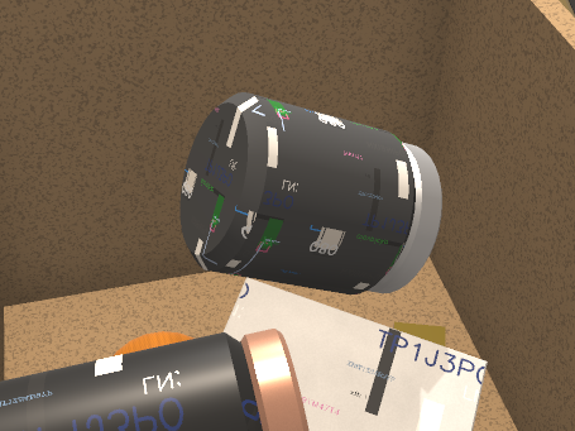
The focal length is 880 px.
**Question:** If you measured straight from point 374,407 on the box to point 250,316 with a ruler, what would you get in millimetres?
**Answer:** 65

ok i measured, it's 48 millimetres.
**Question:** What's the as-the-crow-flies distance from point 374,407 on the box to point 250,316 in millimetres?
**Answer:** 48

